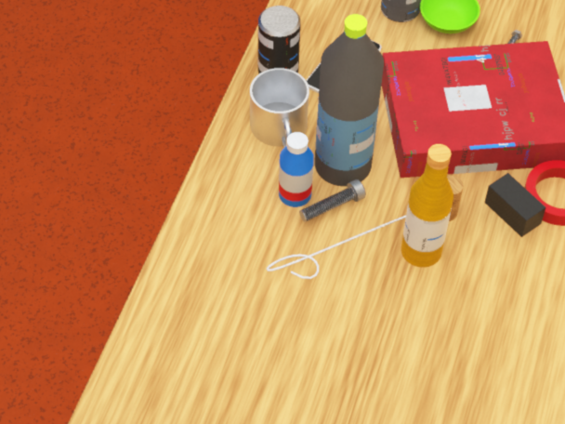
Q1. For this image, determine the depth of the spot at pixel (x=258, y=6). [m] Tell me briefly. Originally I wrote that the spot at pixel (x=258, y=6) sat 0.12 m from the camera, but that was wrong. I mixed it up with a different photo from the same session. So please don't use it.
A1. Looks like 3.46 m.

